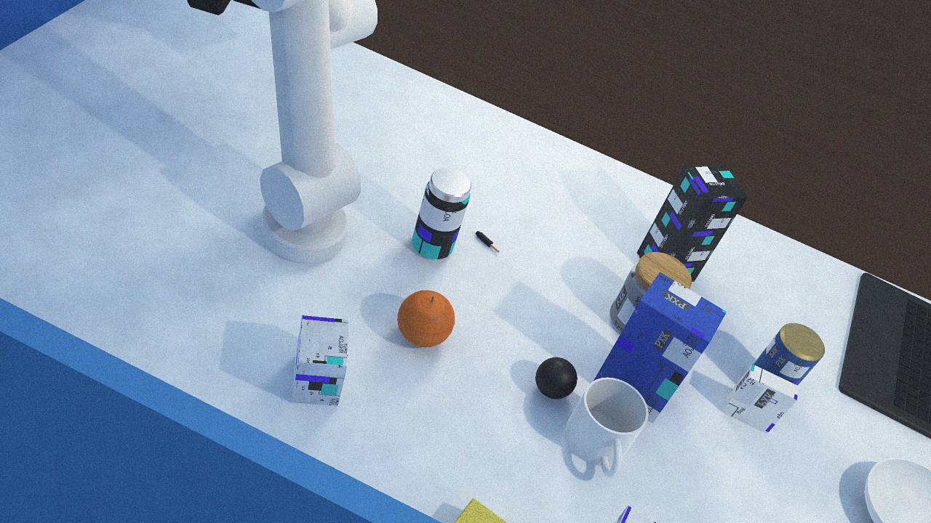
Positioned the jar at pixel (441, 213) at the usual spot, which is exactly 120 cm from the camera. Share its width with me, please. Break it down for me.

Depth ~ 120.0 cm, as given
Edges: (420, 206), (461, 220)
Apparent span = sqrt((461 - 420)**2 + (220 - 206)**2) = 43 px
Focal length ~ 880 px
Real span = depth * apparent span / focal length = 120.0 * 43 / 880 = 5.9 cm
